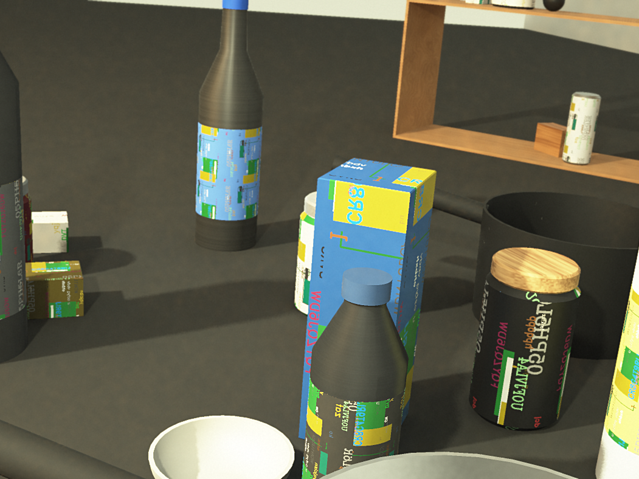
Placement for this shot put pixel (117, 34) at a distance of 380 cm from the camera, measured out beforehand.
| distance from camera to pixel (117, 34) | 380 cm. |
